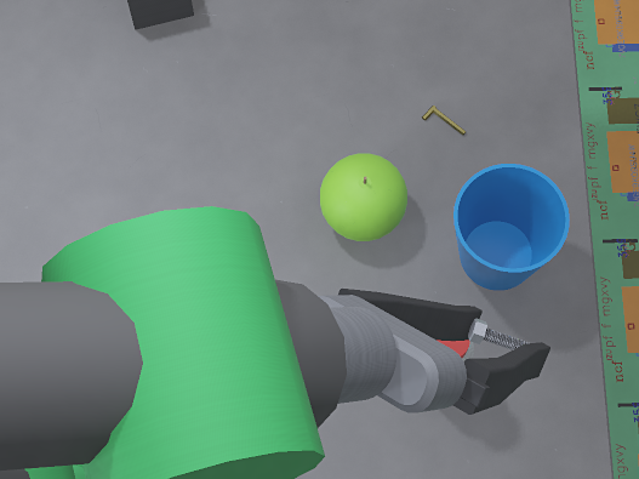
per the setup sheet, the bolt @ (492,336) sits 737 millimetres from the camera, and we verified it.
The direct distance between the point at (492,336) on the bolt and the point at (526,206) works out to 271 millimetres.
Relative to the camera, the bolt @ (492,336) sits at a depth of 737 millimetres.
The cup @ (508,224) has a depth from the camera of 1021 millimetres.
